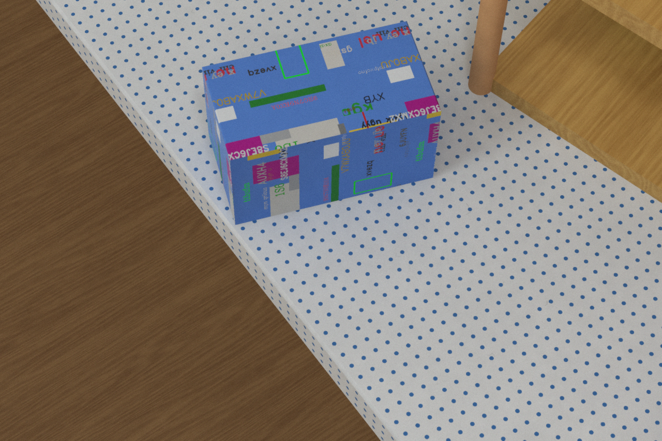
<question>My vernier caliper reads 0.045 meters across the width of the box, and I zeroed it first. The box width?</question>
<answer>0.045 meters.</answer>
